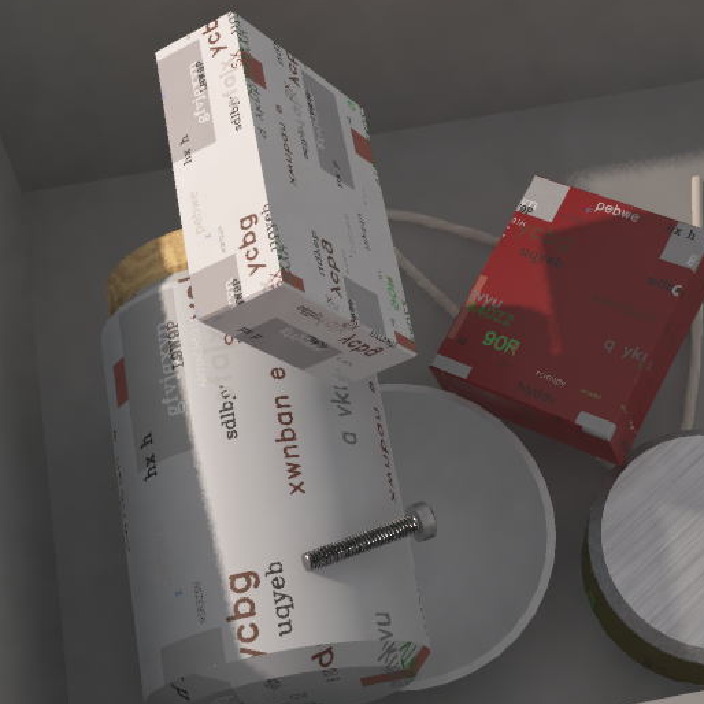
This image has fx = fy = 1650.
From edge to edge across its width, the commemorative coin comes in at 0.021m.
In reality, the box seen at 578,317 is 0.077m wide.
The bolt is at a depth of 0.486m.
